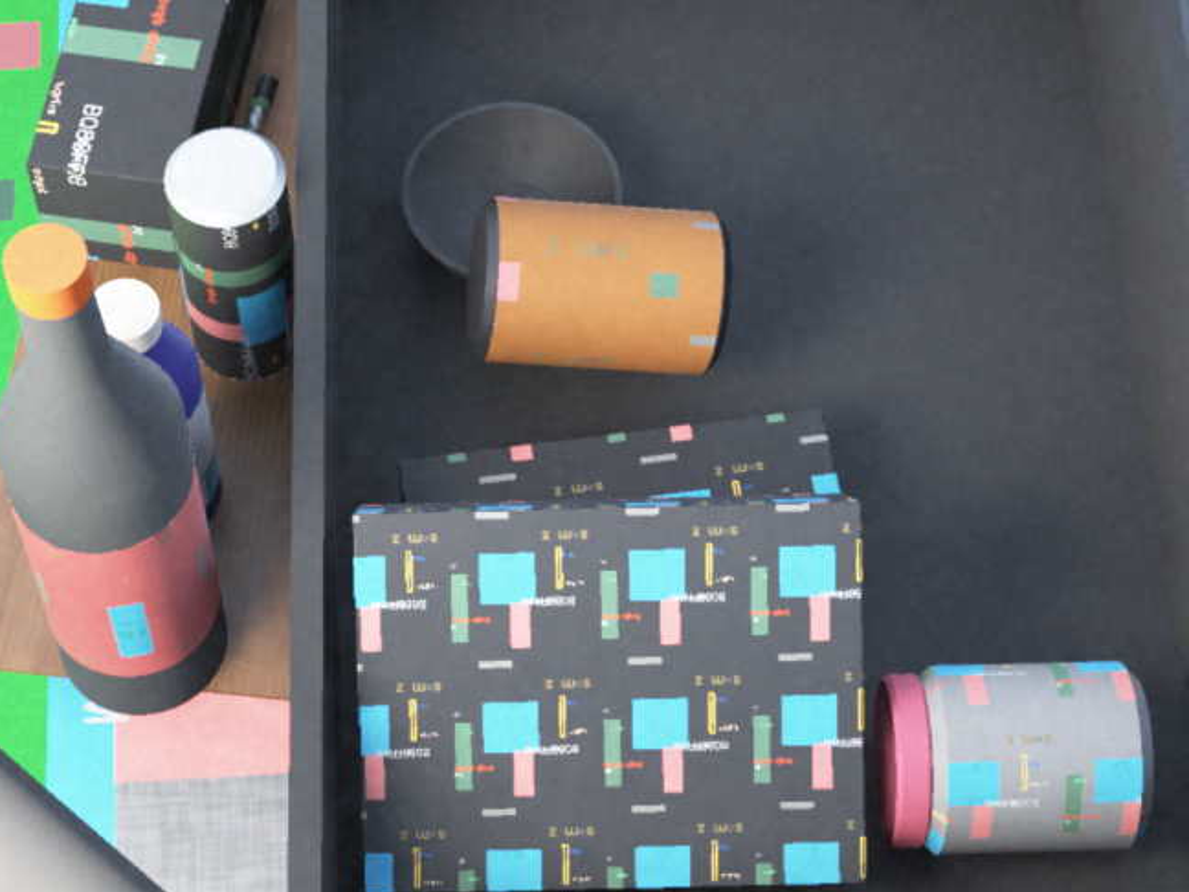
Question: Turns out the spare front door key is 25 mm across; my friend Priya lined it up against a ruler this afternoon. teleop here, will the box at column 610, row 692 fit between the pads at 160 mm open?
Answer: Nope.

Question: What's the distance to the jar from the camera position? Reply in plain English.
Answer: Measured from the camera, the jar is 1152 mm away.

